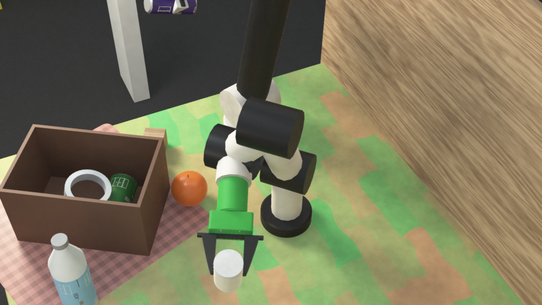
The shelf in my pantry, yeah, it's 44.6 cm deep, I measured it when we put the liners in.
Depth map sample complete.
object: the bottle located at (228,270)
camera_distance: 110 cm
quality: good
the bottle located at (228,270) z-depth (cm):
110
